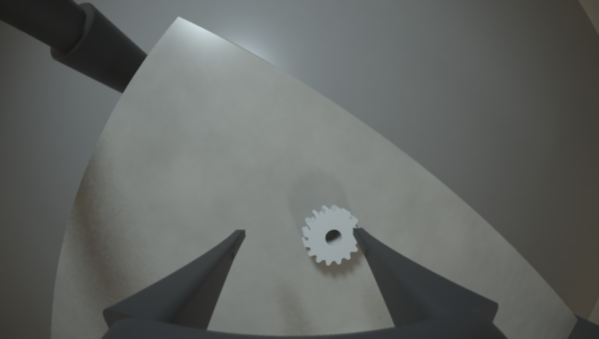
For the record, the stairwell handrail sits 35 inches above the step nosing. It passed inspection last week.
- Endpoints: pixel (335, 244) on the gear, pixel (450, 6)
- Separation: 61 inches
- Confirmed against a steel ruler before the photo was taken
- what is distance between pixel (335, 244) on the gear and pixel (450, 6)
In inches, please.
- 61 inches
